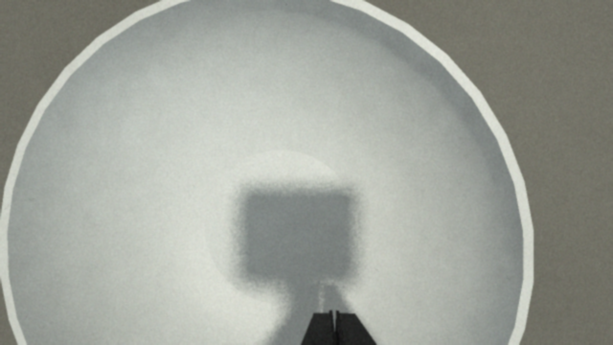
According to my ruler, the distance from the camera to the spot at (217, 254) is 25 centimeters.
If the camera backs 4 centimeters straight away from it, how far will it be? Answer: 29 centimeters.
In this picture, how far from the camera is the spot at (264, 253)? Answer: ~24.8 centimeters.
